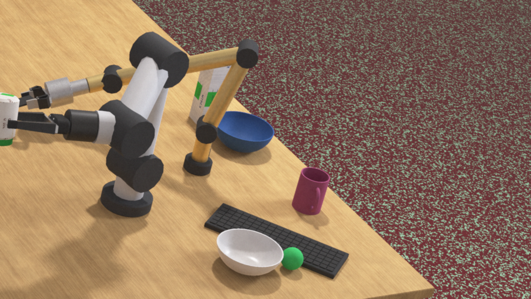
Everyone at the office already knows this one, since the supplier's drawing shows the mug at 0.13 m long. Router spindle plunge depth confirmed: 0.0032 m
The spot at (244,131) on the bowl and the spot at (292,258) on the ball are 0.7 m apart.
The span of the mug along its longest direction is 0.13 m.
